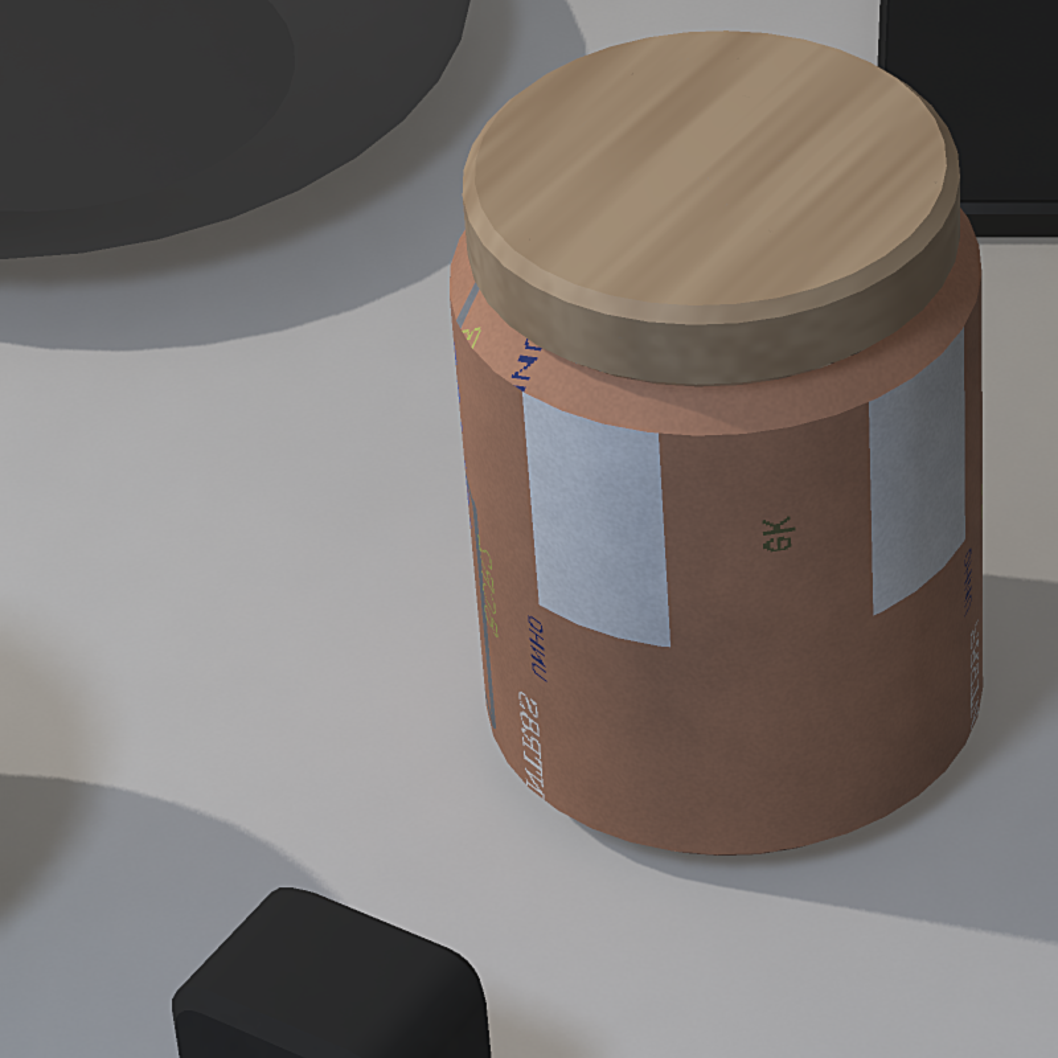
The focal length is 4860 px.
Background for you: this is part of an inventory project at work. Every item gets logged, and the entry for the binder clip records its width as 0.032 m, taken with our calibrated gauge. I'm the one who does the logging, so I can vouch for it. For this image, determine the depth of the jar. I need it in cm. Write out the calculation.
Real span ≈ 8.0 cm
Endpoints: (463, 443), (981, 443)
Span in pixels = 981 − 463 = 518 px
Depth = focal length × real span ÷ span in pixels = 4860 × 8.0 ÷ 518 = 75.1 cm
